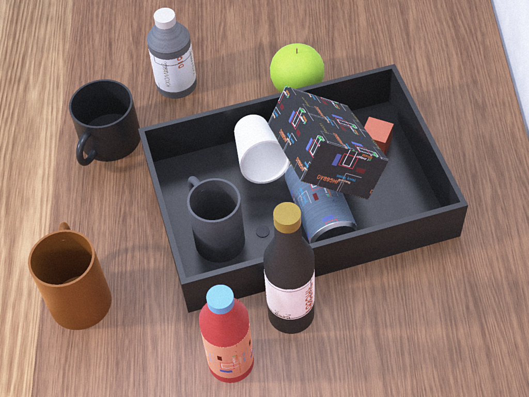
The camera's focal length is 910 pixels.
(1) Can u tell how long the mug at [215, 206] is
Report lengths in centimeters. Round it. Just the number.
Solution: 12
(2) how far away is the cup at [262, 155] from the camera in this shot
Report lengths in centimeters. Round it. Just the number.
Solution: 129
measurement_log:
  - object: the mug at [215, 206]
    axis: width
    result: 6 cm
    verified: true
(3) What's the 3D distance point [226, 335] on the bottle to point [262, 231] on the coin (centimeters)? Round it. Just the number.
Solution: 23
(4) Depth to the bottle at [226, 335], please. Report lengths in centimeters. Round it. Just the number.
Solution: 93
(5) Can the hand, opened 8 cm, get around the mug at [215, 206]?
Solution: yep
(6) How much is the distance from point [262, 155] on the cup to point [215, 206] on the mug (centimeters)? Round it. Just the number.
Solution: 10
